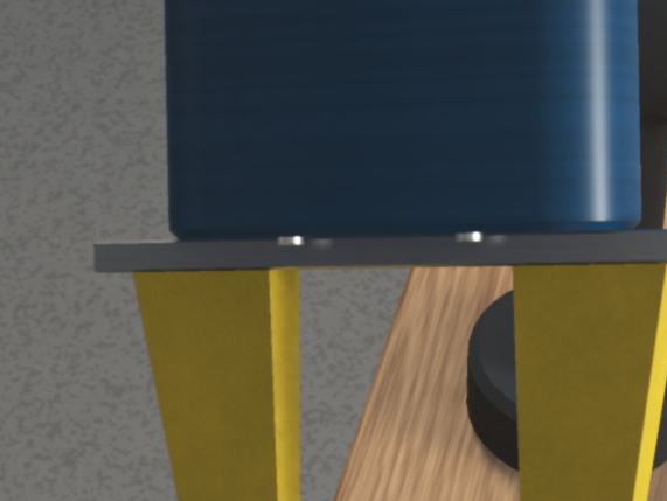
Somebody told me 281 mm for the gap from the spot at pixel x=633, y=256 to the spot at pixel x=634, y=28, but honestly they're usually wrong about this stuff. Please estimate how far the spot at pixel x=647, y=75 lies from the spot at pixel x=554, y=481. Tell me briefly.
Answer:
Somewhere around 372 mm.
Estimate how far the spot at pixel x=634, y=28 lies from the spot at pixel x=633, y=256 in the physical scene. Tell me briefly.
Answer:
Approximately 42 mm.
